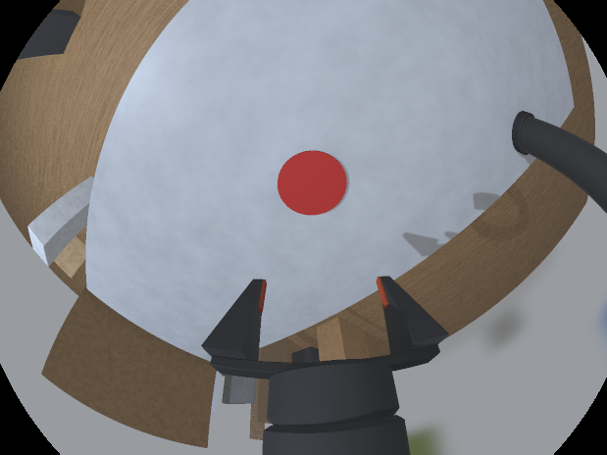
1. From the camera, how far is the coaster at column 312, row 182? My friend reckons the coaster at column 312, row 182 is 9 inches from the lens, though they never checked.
Approximately 11.1 inches.
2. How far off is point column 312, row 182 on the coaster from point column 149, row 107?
Approximately 10.4 inches.
